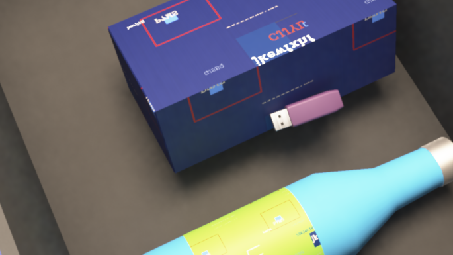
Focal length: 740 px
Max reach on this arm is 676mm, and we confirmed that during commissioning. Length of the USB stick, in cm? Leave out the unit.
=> 5
